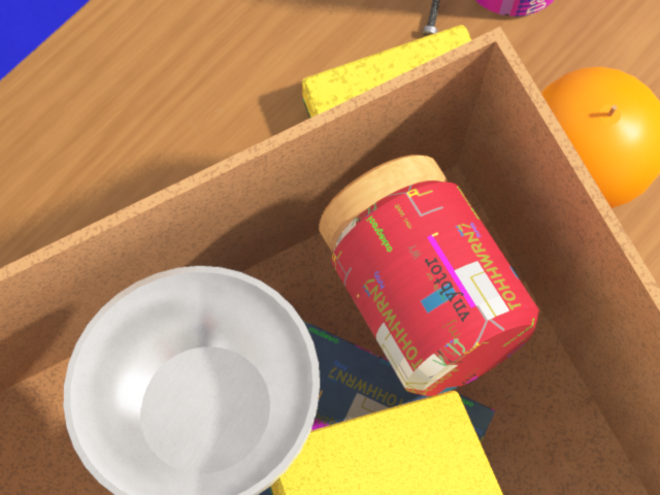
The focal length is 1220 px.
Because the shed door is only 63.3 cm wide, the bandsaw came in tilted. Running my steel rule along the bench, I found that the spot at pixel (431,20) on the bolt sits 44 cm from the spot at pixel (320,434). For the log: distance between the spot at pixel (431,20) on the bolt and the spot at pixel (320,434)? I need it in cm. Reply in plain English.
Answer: As the crow flies, the spot at pixel (431,20) on the bolt to the spot at pixel (320,434) is 44 cm.
